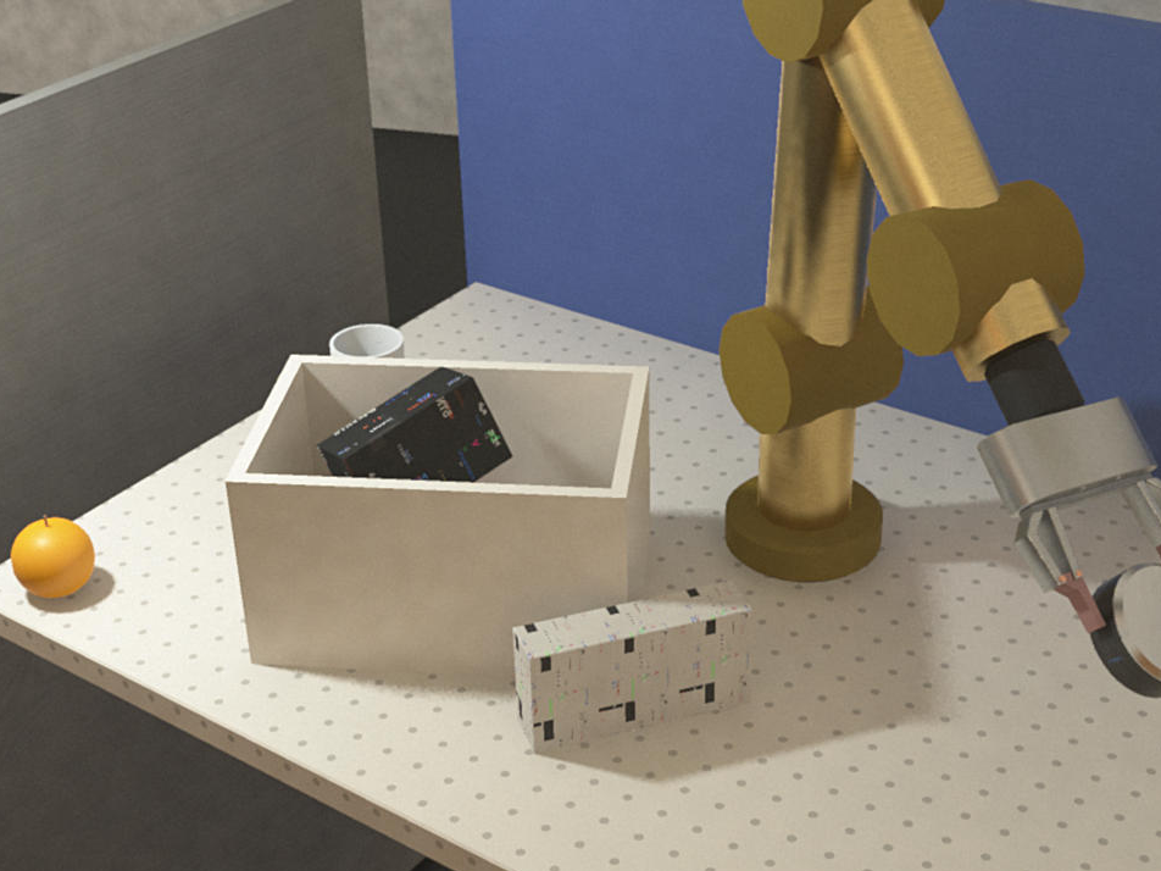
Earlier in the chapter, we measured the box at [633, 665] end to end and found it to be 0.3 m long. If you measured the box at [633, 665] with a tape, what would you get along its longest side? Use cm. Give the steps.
Actual span = 30.0 cm (from the question)
So the length is 30.0 cm.
